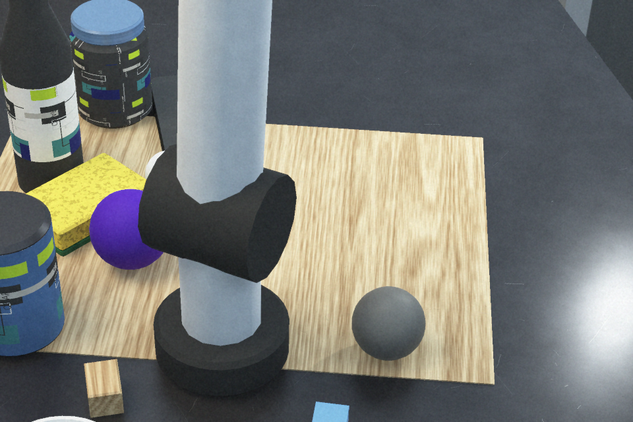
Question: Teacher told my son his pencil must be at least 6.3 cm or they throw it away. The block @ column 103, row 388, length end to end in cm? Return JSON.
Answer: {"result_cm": 4}

